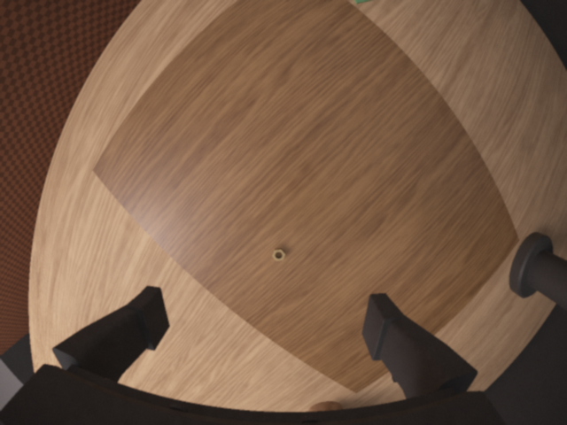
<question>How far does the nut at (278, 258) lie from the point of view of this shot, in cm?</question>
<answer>20.9</answer>
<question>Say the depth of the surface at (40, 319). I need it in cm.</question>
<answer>24.4</answer>
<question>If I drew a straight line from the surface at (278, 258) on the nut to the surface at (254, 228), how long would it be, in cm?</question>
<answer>3.2</answer>
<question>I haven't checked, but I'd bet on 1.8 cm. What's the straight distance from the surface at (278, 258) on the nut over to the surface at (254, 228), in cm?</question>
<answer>3.2</answer>
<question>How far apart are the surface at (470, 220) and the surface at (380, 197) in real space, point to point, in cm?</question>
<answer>11.1</answer>
